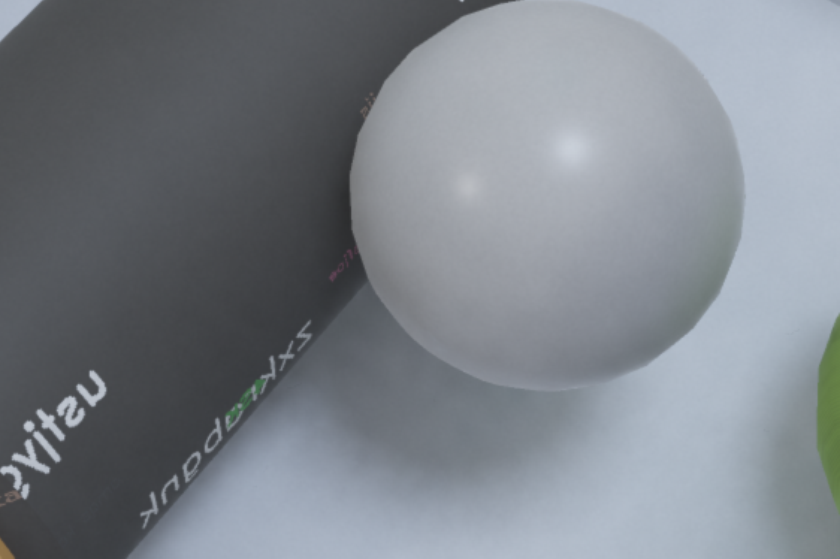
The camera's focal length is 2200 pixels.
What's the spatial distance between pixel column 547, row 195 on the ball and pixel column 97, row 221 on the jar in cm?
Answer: 6.5 cm
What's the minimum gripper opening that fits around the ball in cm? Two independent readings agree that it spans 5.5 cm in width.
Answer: 5.5 cm
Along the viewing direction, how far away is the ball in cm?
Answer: 29.4 cm
